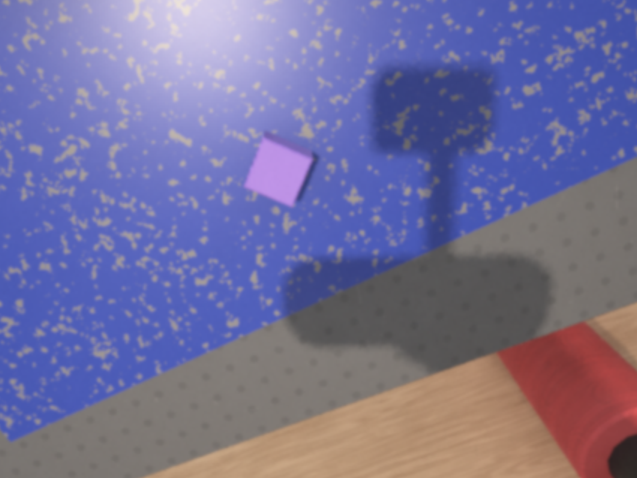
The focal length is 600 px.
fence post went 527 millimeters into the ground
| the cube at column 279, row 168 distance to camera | 352 millimeters |
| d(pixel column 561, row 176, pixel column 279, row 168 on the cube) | 183 millimeters |
